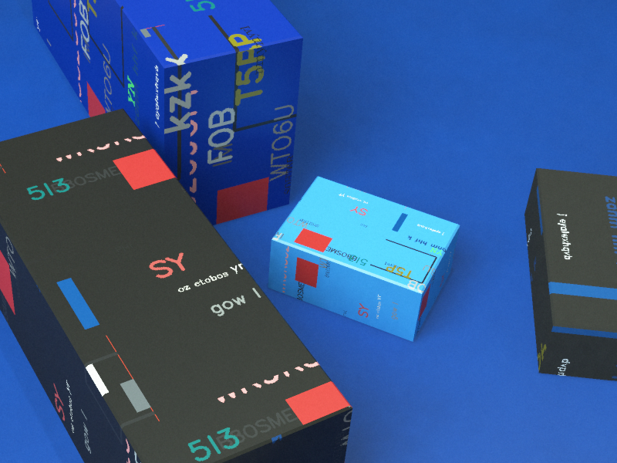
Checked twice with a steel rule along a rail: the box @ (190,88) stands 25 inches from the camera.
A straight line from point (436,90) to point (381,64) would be 1.8 inches long.
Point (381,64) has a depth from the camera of 33.3 inches.
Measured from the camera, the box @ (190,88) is 25 inches away.
